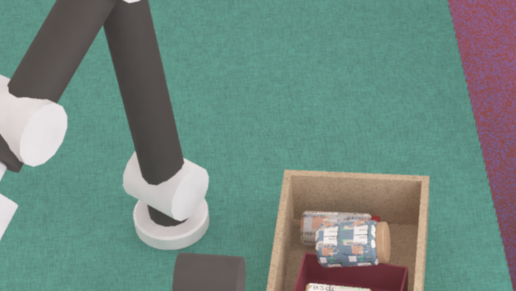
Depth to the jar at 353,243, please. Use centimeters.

The distance between the lens and the jar at 353,243 is 275 cm.

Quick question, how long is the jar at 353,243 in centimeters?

The overall length of the jar at 353,243 works out to 13 cm.

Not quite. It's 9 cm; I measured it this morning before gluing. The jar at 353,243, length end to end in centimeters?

The overall length of the jar at 353,243 works out to 9 cm.

